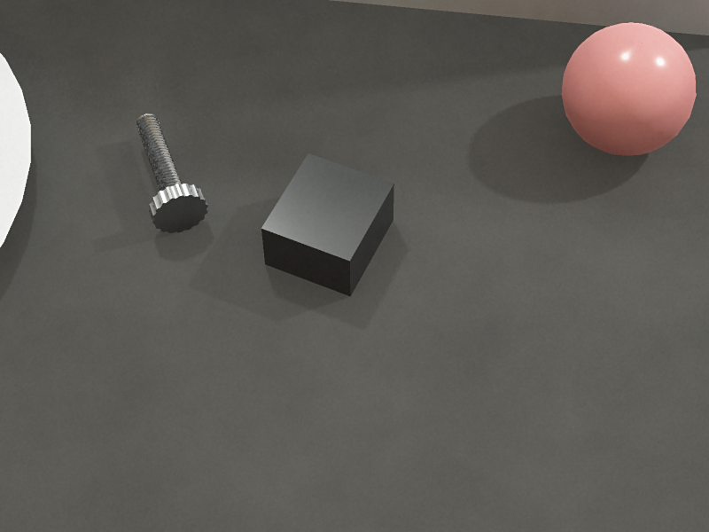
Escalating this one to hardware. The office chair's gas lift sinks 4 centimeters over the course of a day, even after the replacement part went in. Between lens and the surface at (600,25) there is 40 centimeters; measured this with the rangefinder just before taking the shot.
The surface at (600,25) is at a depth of 40 centimeters.
